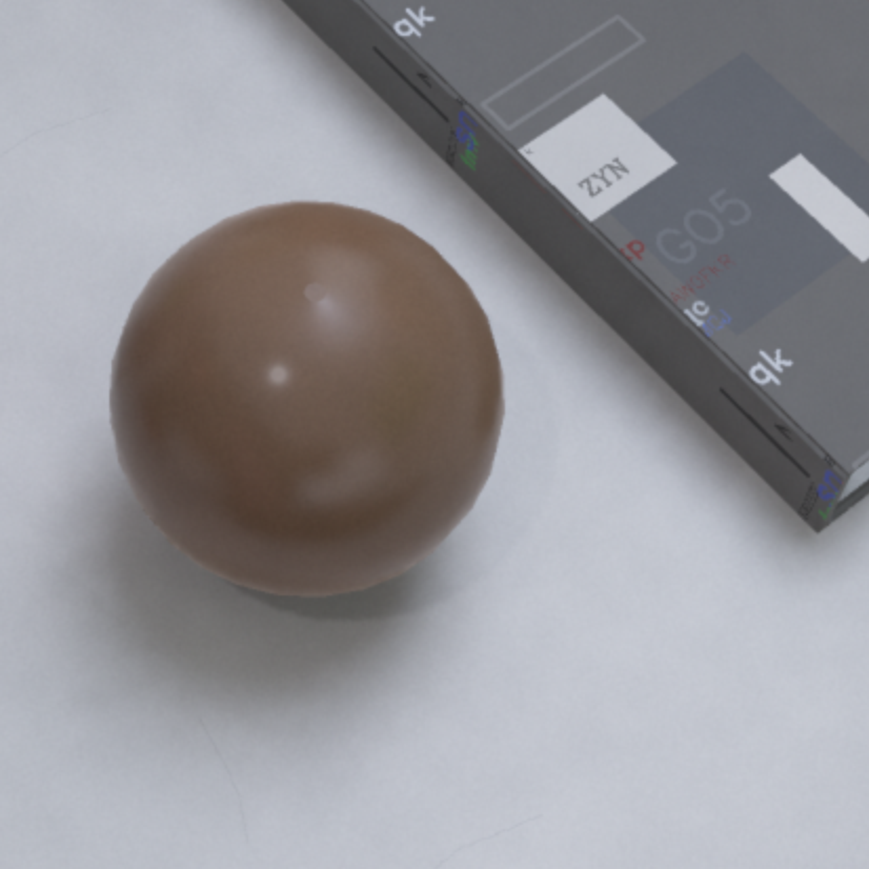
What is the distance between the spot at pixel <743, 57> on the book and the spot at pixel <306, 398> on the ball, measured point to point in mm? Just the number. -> 139
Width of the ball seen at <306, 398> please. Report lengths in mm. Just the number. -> 64
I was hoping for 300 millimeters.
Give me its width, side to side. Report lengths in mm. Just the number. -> 64
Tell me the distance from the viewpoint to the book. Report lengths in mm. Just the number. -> 468
